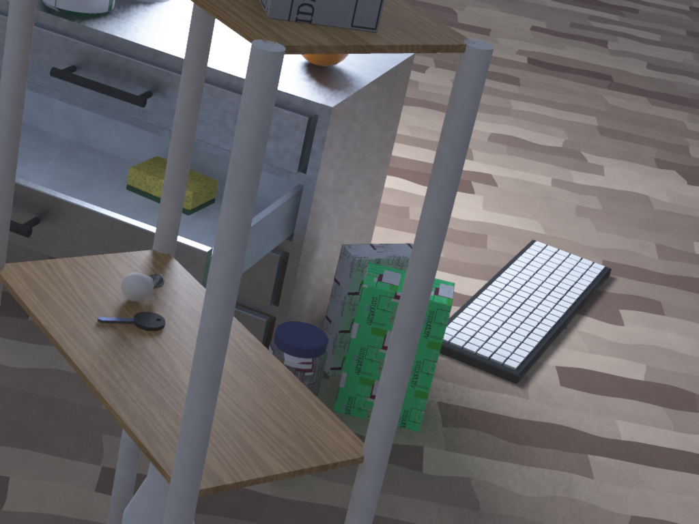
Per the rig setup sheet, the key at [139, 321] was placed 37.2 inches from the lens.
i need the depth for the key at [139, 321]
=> 37.2 inches.
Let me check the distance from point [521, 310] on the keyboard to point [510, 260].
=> 5.4 inches.
